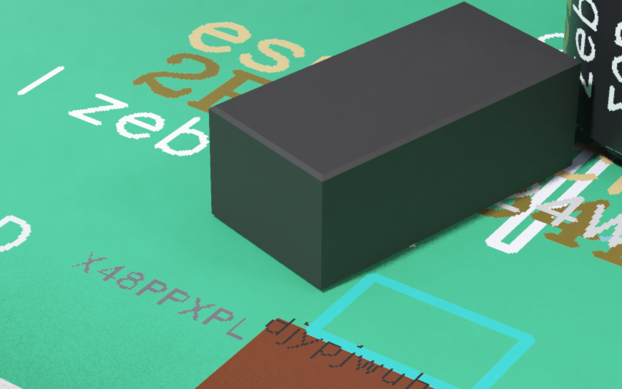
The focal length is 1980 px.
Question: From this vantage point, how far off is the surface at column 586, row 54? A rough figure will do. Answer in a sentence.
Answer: Measured from the camera, the surface at column 586, row 54 is 40 cm away.

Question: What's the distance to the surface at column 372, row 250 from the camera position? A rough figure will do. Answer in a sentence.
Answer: Measured from the camera, the surface at column 372, row 250 is 37 cm away.

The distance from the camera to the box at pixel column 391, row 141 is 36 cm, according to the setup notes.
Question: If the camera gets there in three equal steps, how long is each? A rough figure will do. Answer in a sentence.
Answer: That would be 12 cm.

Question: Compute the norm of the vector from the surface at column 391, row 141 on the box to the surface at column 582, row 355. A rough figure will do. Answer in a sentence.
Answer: The straight-line distance between the surface at column 391, row 141 on the box and the surface at column 582, row 355 is 5 cm.

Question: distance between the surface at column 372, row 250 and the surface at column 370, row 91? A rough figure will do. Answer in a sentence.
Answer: In the real scene, the surface at column 372, row 250 and the surface at column 370, row 91 are separated by 3 cm, point to point.

